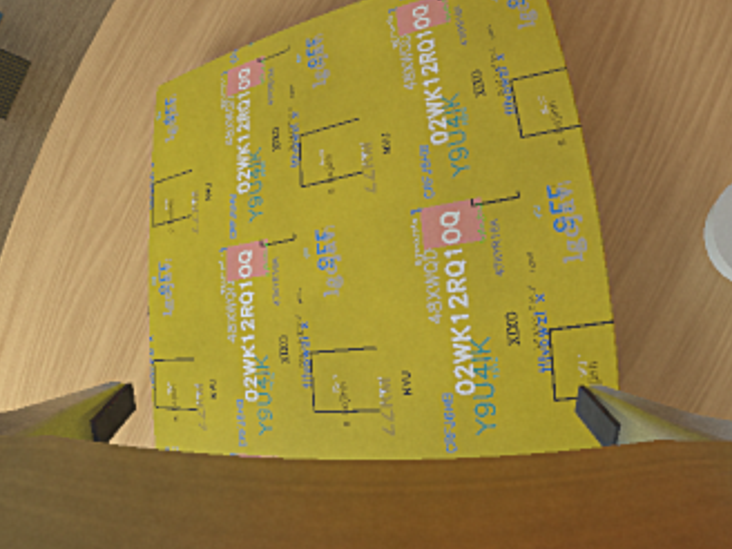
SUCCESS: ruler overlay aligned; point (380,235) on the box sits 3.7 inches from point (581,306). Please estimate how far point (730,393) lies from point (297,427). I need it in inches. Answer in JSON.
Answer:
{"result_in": 7.9}
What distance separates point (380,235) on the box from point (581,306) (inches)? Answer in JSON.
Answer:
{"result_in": 3.7}
